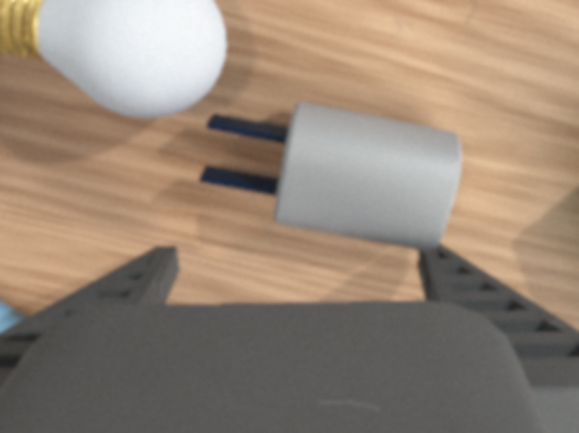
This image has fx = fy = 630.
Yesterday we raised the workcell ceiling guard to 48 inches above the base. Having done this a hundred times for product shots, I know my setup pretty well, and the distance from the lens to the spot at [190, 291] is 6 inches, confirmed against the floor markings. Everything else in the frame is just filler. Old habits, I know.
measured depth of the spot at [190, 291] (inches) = 6
